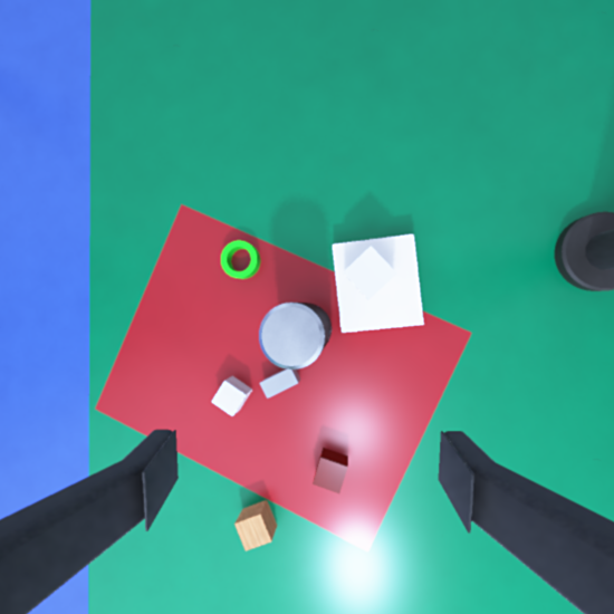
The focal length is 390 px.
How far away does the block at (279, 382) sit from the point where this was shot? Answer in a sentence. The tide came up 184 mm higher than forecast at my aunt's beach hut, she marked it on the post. Relative to the camera, the block at (279, 382) sits at a depth of 486 mm.
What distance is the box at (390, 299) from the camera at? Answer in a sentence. The z-distance from the camera to the box at (390, 299) is 464 mm.
